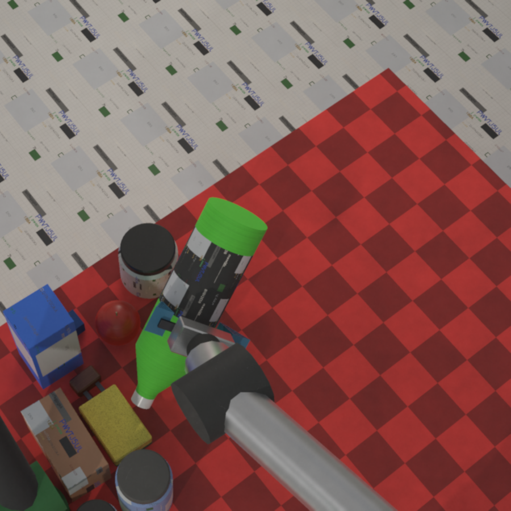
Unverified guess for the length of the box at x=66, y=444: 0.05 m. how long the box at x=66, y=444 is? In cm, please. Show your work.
Distance ≈ 142.1 cm
Edges: (40, 399), (93, 488)
Size in pixels = √((93 − 40)² + (488 − 399)²) = 104 px
Focal length ≈ 1030 px
Physical size = distance × size in pixels / focal length = 142.1 × 104 / 1030 = 14.3 cm
